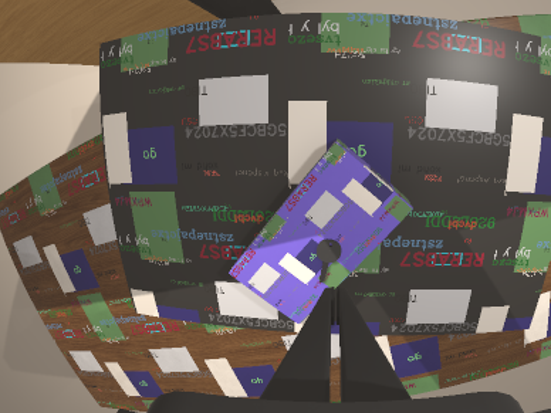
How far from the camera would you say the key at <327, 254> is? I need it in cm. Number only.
35.8

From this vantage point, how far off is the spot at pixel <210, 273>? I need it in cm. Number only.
44.9

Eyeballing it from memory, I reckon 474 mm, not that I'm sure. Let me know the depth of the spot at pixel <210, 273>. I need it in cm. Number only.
44.9

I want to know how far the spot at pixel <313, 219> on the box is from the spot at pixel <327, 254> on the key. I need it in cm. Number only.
4.2

